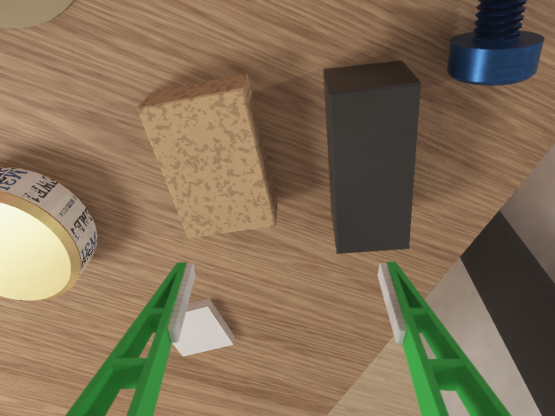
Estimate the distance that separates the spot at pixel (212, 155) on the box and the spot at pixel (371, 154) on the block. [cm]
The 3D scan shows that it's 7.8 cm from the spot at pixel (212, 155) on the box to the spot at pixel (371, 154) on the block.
7.8 centimeters.
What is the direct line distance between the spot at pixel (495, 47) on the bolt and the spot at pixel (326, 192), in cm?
11.4 centimeters.
